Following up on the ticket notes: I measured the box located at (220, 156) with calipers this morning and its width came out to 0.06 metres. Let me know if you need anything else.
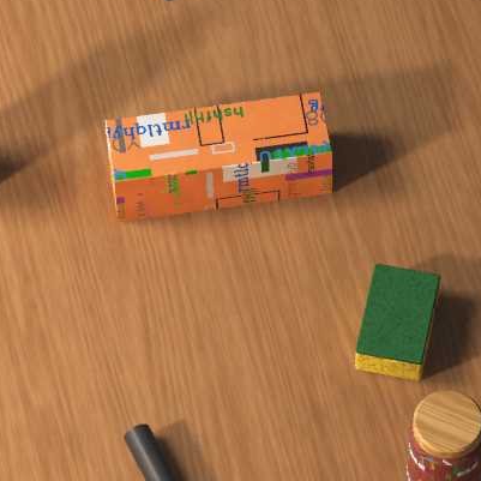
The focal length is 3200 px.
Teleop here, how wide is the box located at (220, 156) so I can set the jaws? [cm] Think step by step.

True size ≈ 6.0 cm (your figure)
So the width is 6.0 cm.
